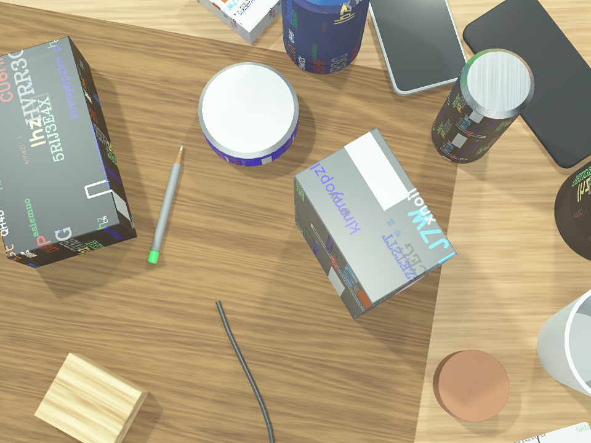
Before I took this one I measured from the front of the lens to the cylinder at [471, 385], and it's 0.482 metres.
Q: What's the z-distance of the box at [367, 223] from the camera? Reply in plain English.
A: The camera is 0.387 metres from the box at [367, 223].
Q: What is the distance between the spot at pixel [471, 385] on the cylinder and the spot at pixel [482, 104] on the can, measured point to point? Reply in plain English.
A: I get 0.173 metres.
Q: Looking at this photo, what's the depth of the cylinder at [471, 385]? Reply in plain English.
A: It's 0.482 metres, as stated.
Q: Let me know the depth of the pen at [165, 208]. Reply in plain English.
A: That's 0.517 metres.
